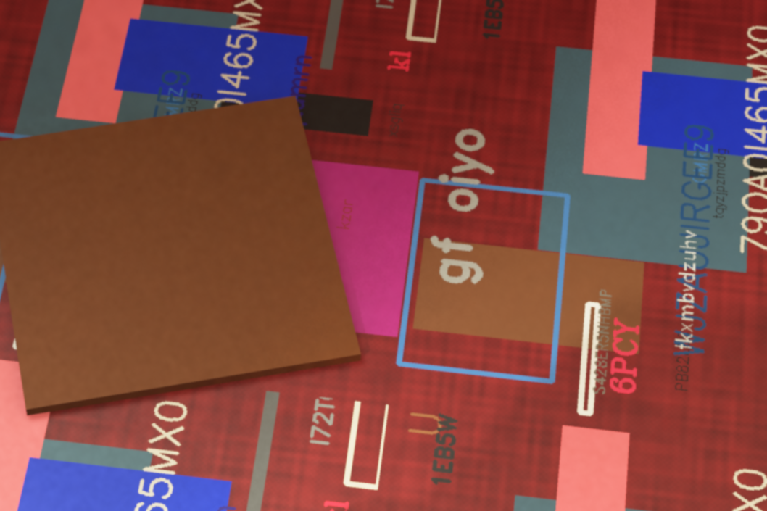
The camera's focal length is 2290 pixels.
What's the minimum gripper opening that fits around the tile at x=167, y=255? approximately 10.3 cm
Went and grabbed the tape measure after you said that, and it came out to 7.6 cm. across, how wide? 7.6 cm
